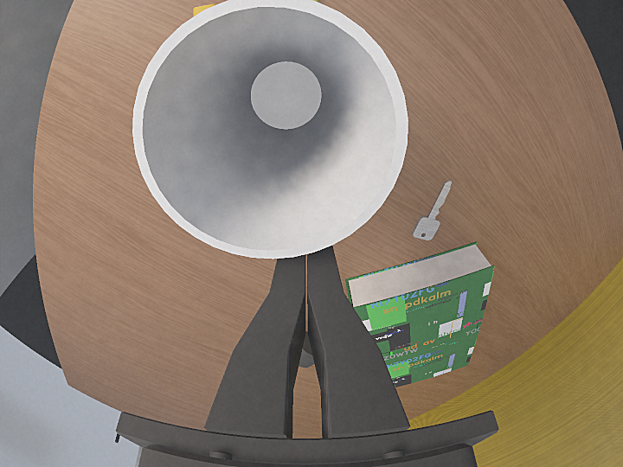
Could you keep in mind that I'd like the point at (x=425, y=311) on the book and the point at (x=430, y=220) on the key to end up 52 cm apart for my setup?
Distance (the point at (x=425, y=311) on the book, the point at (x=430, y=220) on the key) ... 7.7 cm
